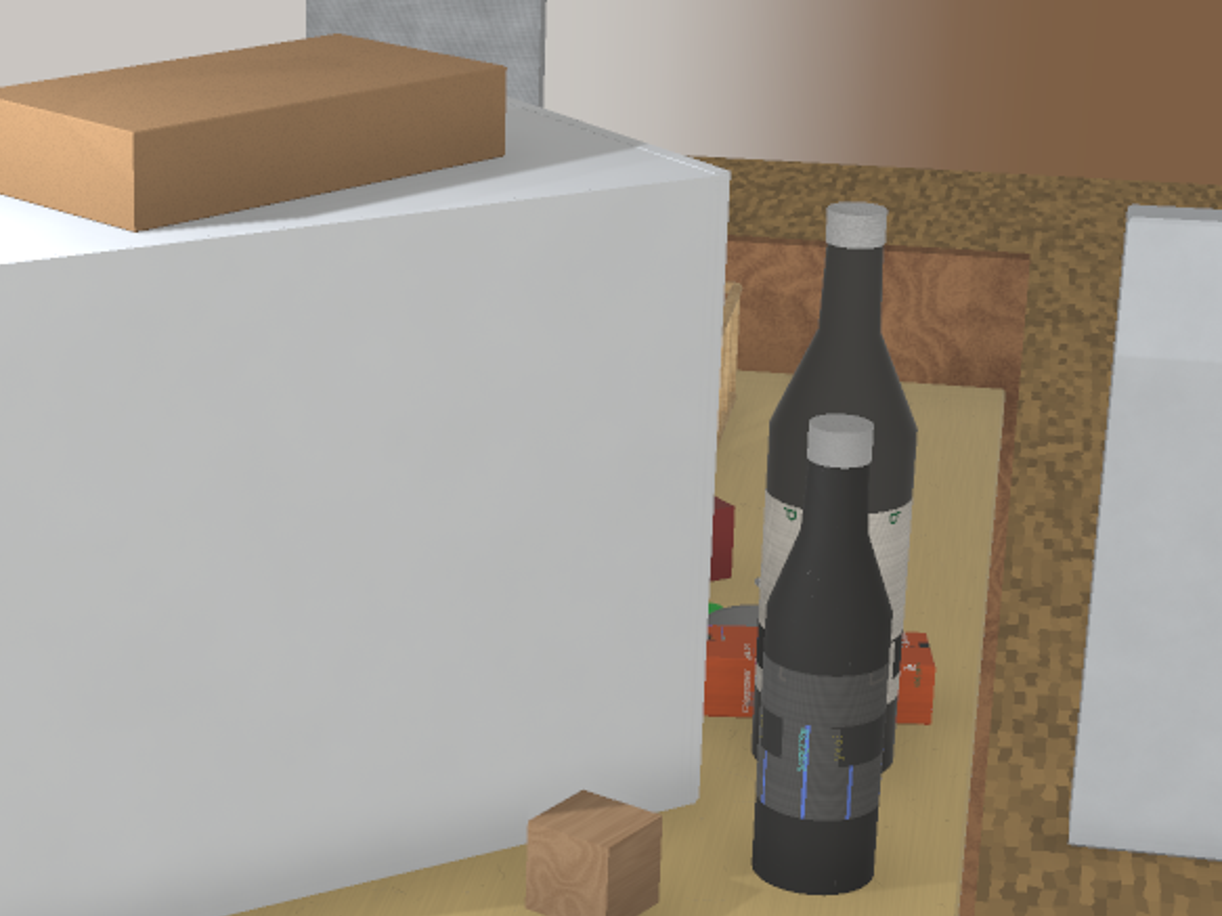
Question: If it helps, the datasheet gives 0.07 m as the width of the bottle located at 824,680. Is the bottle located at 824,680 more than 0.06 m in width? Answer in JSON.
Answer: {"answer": true}

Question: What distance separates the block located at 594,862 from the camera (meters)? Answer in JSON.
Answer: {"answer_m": 1.65}

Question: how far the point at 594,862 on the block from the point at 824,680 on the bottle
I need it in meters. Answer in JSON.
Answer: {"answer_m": 0.17}

